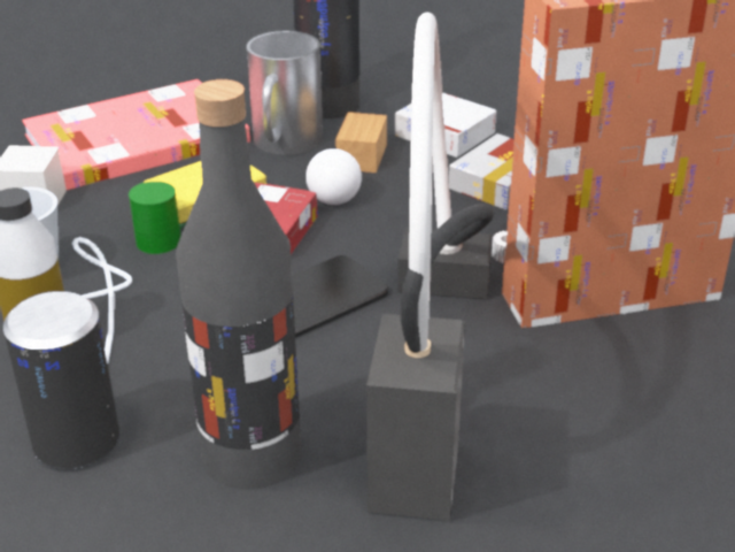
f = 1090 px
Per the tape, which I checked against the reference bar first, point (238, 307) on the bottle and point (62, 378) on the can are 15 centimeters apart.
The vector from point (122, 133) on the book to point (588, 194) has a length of 57 centimeters.
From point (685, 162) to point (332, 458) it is 37 centimeters.
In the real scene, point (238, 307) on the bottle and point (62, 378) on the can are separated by 15 centimeters, point to point.
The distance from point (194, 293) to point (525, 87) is 32 centimeters.
